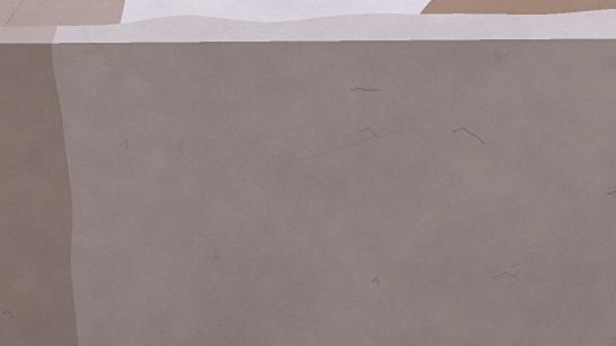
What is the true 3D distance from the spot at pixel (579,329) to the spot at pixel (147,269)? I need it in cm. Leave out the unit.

10.5

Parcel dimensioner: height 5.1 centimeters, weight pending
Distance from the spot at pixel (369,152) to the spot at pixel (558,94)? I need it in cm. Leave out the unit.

4.7

